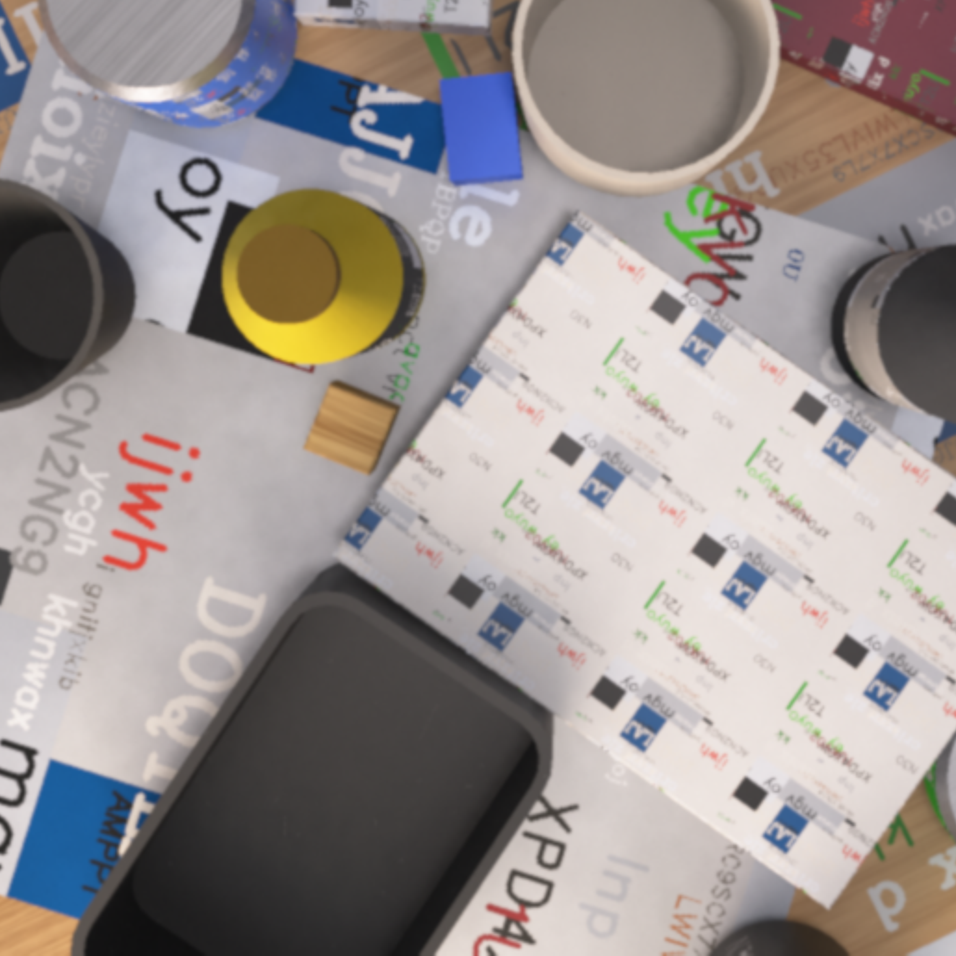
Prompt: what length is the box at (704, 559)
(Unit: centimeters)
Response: About 22.1 centimetres.

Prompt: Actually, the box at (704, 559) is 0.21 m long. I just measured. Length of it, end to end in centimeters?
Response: 21 centimetres.

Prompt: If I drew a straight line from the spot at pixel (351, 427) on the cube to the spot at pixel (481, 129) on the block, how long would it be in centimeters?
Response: About 11.7 centimetres.

